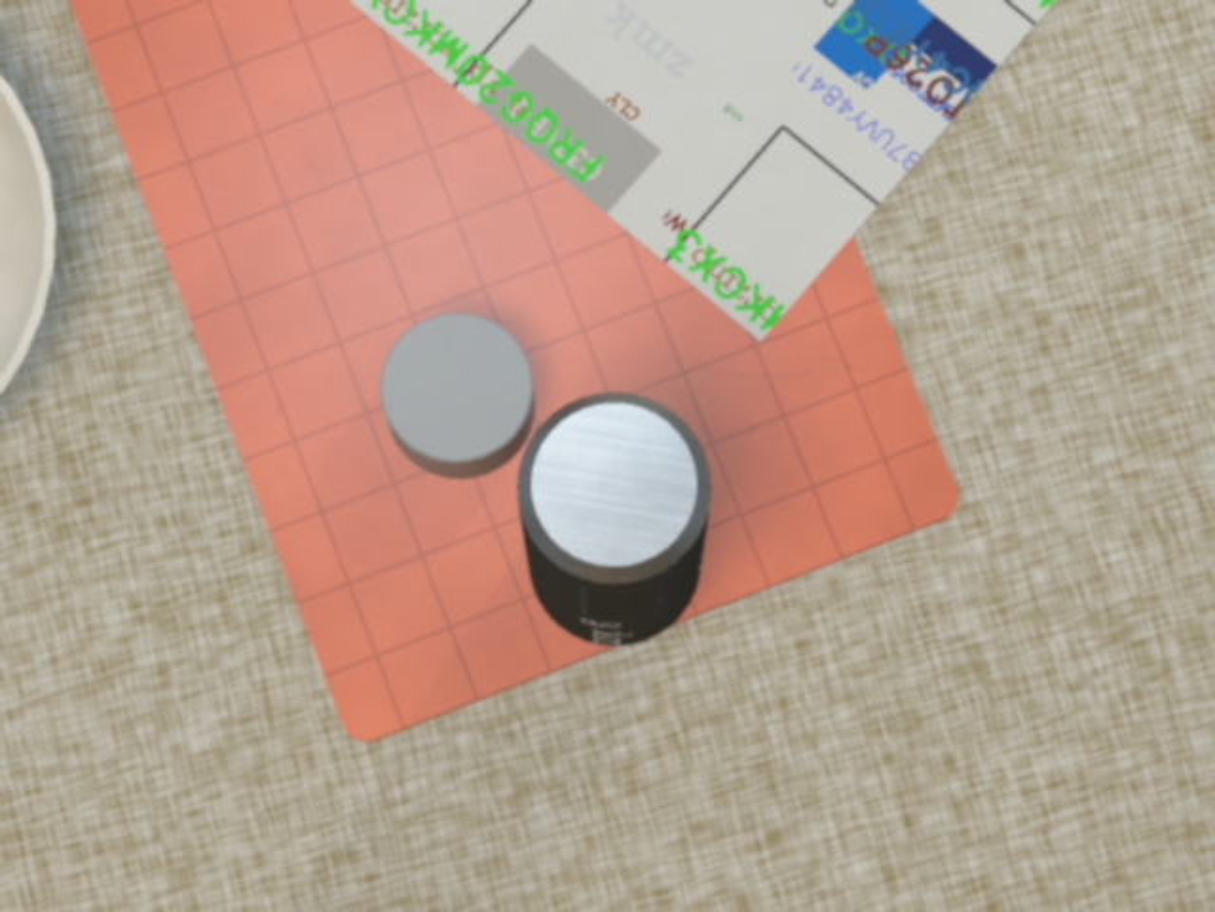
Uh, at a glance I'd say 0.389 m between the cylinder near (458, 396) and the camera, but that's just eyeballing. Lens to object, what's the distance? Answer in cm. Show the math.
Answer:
Actual size ≈ 4.5 cm
Edge pixels: (386, 413), (532, 377)
Size in the image = sqrt((532 - 386)^2 + (413 - 377)^2) = 150 px
Focal length ≈ 3610 px
Depth = focal length * actual size / size in the image = 3610 * 4.5 / 150 = 108.3 cm
